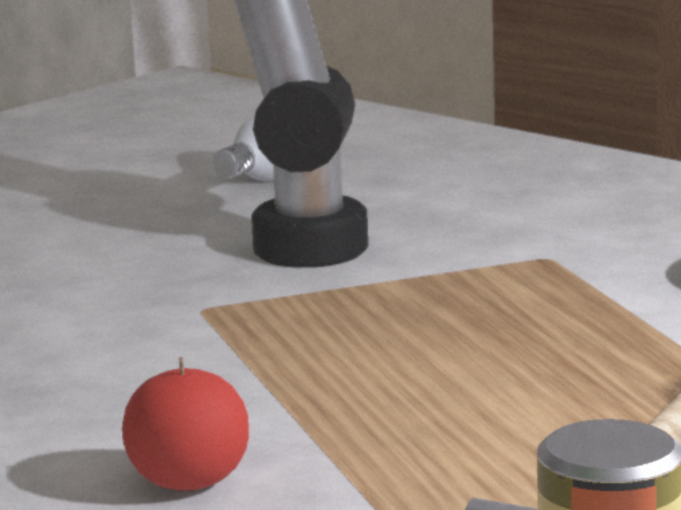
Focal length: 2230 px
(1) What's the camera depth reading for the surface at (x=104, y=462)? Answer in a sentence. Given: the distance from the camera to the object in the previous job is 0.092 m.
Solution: The camera sees the surface at (x=104, y=462) at a depth of 1.327 m.
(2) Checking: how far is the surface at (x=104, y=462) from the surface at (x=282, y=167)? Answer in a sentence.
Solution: The direct distance between the surface at (x=104, y=462) and the surface at (x=282, y=167) works out to 0.386 m.
